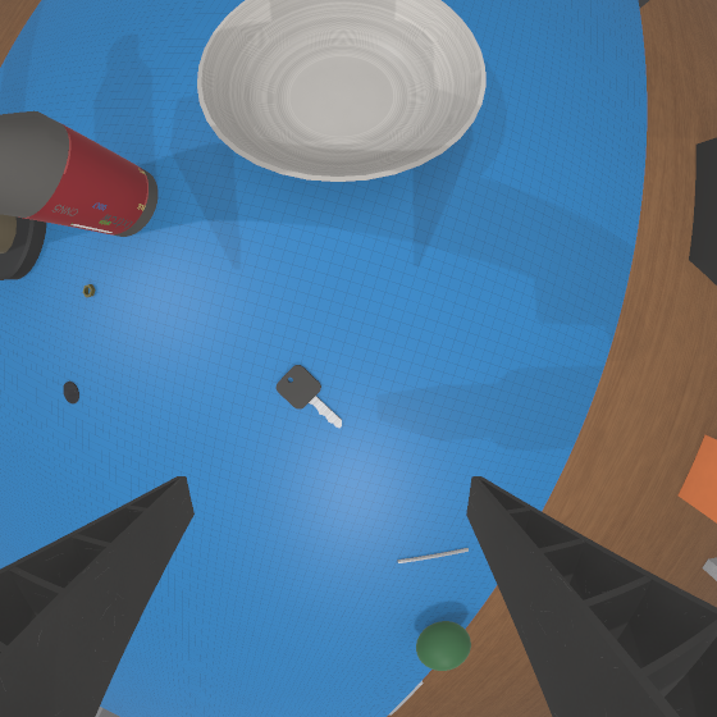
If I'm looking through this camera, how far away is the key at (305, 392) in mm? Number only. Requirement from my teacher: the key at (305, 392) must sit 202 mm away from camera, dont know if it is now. 247
